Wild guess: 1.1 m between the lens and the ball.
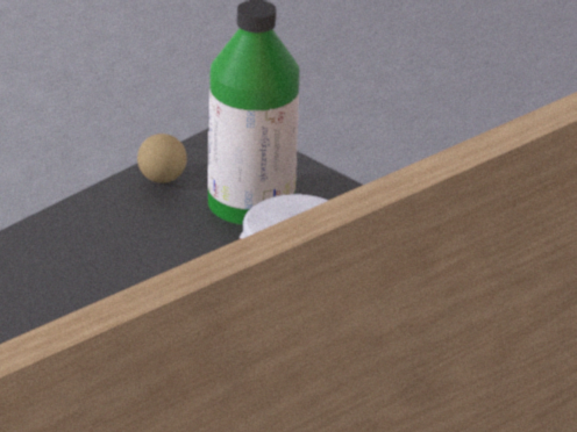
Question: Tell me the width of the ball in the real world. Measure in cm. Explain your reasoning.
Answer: Distance from the camera: about 216.9 cm
Edge pixels: (137, 158), (185, 158)
Size in pixels = 185 - 137 = 48 px
Focal length: about 2700 px
Real size = distance from the camera * size in pixels / focal length = 216.9 * 48 / 2700 = 3.9 cm
